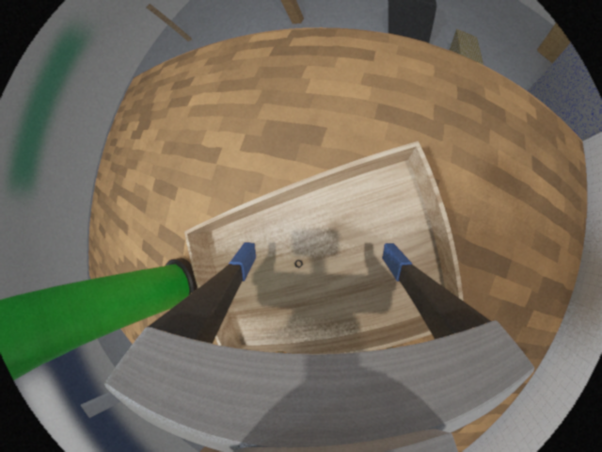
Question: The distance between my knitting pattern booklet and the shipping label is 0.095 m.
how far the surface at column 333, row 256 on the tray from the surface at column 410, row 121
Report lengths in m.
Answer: 0.2 m.

